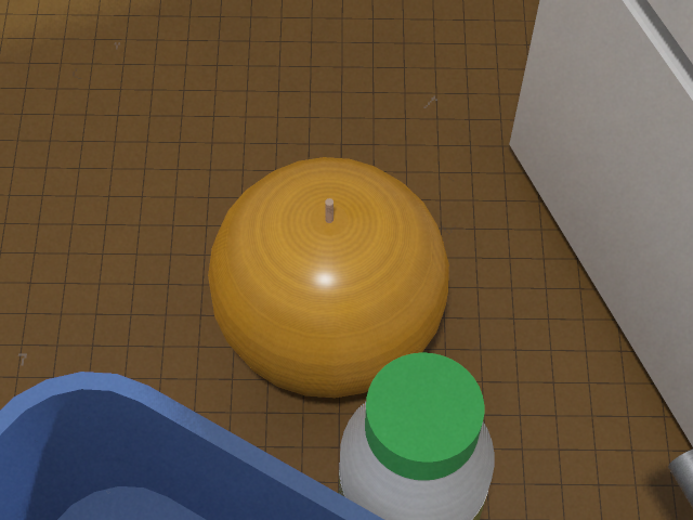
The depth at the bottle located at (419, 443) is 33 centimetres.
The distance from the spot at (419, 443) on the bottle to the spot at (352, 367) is 8.2 centimetres.
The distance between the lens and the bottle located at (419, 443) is 33 centimetres.
